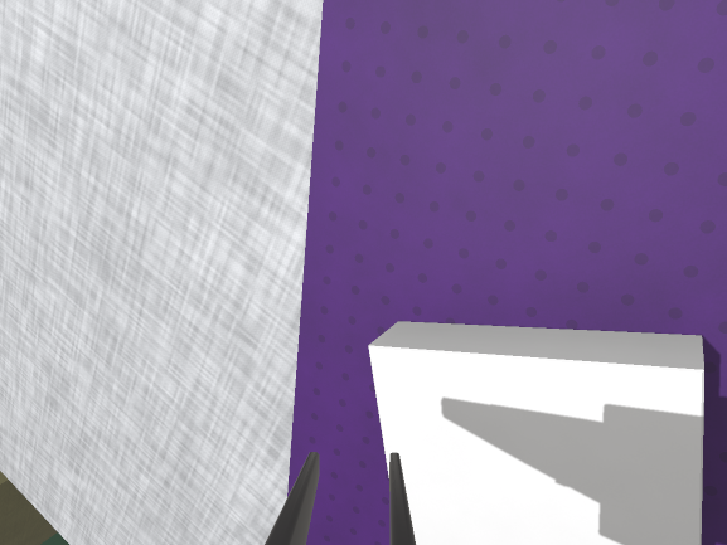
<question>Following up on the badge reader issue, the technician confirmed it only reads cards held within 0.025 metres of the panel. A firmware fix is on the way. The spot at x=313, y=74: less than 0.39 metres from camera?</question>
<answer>yes</answer>
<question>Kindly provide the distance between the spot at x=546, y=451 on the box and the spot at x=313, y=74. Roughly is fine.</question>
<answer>~0.2 metres</answer>
